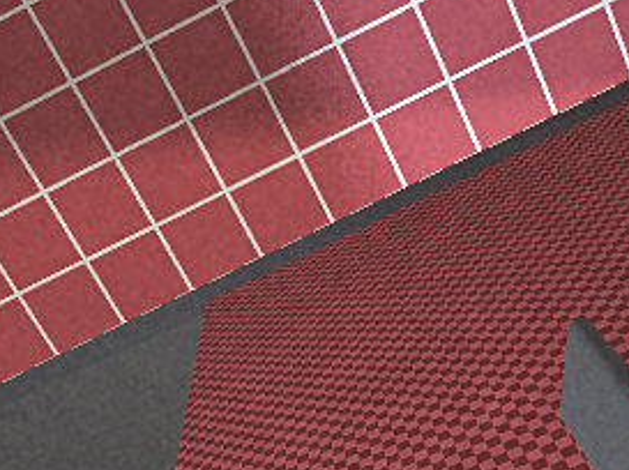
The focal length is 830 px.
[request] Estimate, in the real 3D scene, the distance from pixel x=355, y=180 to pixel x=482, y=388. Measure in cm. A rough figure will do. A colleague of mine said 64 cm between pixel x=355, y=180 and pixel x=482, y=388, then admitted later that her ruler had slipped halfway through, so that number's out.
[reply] I get 47 cm.
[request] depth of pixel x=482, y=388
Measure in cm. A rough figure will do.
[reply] 84 cm, roughly.
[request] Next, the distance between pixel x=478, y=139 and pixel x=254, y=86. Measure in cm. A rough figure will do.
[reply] That's roughly 11 cm.
